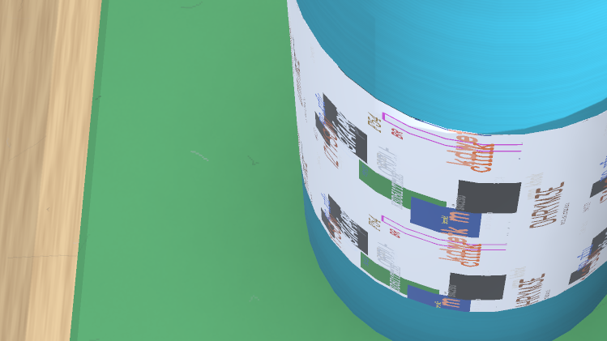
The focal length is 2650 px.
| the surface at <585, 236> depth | 20.6 in. |
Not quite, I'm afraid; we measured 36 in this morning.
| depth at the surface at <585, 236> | 36 in. |
